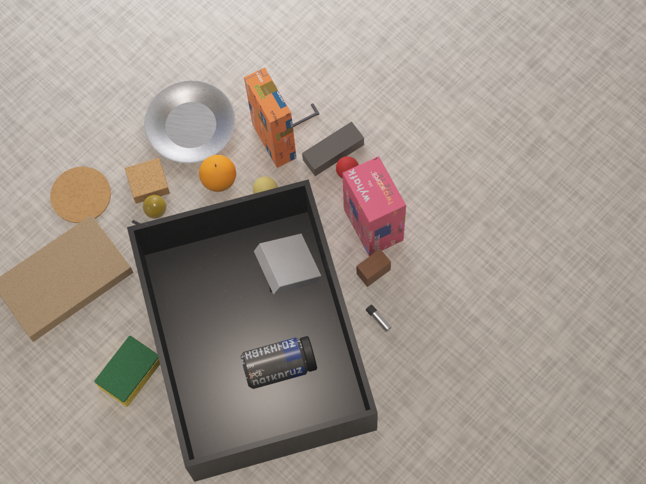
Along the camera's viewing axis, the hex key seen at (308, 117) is 2.36 metres out.
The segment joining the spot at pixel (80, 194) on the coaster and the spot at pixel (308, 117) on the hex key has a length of 0.41 metres.
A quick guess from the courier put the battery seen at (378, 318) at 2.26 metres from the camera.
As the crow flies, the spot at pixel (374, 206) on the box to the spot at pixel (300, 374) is 0.29 metres.
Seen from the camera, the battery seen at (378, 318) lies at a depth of 2.22 metres.
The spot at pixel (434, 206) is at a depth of 2.3 metres.
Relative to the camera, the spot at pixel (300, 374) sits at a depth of 2.17 metres.
